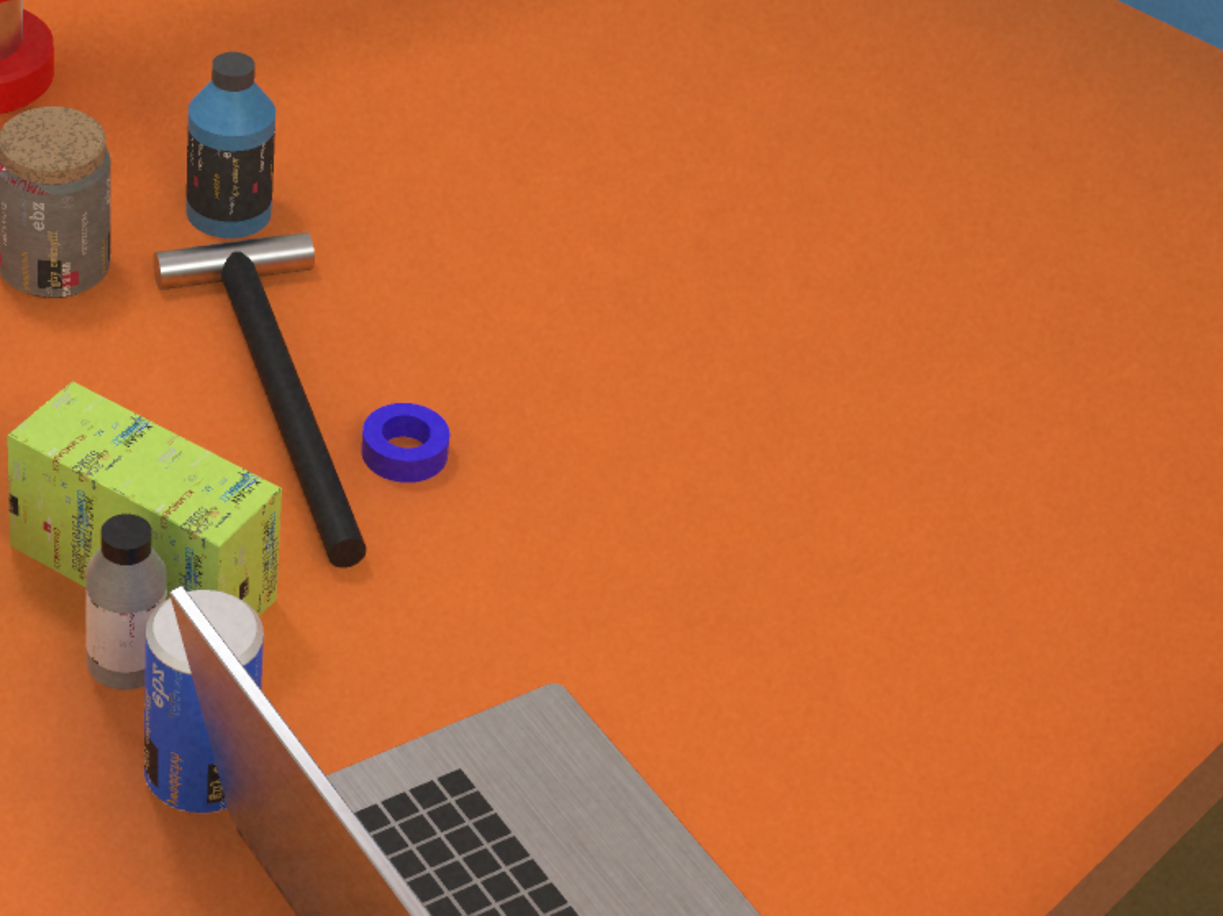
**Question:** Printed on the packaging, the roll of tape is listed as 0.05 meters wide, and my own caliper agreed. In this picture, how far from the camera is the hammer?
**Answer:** The camera is 1.83 meters from the hammer.

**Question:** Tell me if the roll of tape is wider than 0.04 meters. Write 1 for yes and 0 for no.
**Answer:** 1

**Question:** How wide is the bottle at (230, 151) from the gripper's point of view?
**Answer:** 0.05 meters wide.

